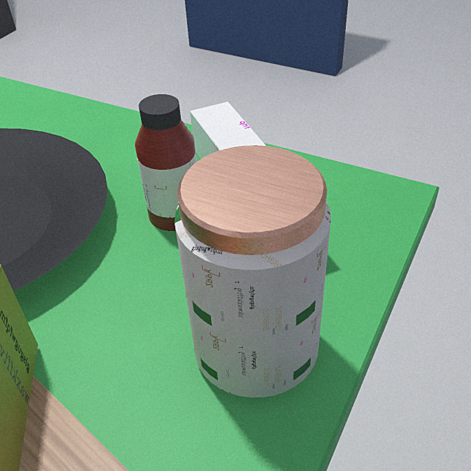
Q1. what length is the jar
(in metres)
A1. 0.155 m

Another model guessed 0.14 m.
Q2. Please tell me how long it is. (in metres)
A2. 0.155 m

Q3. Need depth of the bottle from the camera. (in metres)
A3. 0.44 m

